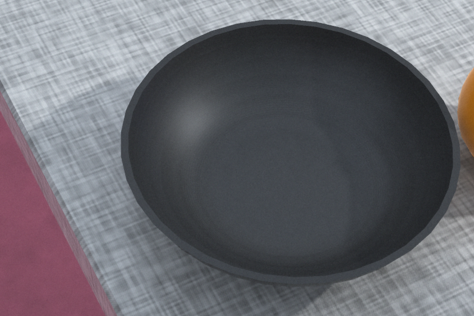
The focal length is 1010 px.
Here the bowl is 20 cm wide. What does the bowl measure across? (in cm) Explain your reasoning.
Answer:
Real size ≈ 20.0 cm (given)
There's nothing to calculate: the width is 20.0 cm.
